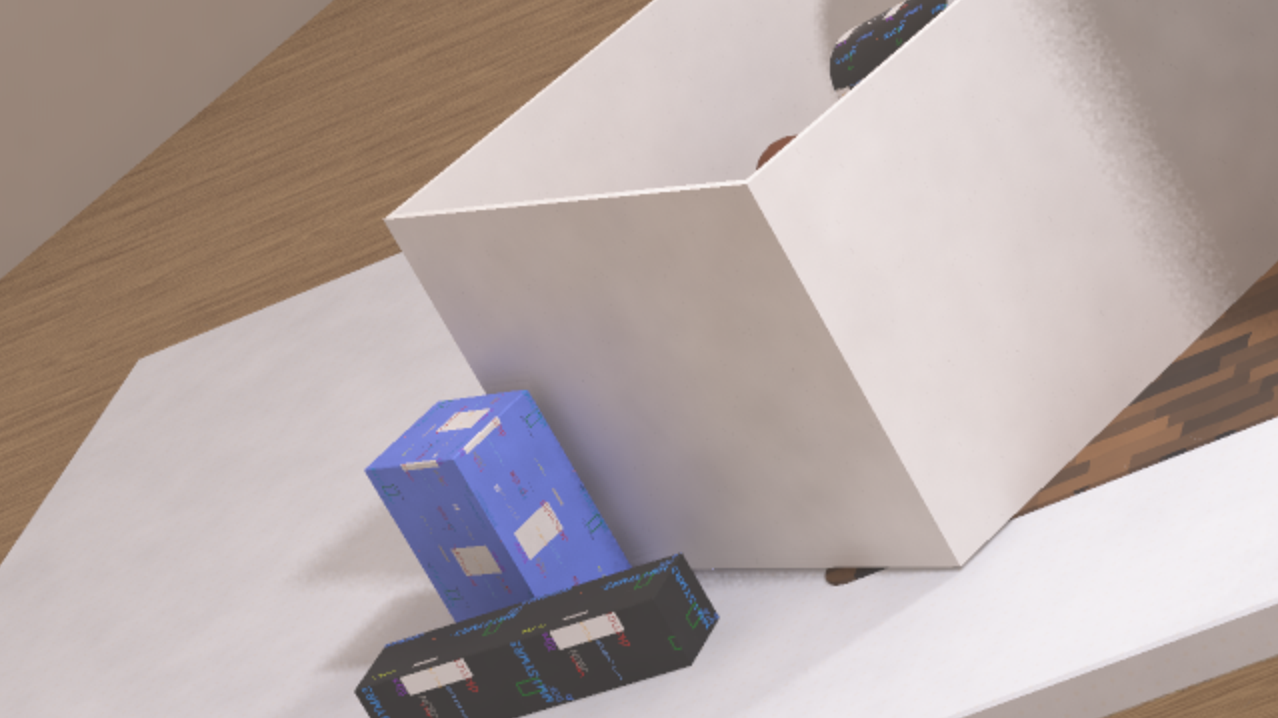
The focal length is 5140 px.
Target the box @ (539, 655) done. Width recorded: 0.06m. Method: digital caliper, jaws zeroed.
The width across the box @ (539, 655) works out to 0.06m.
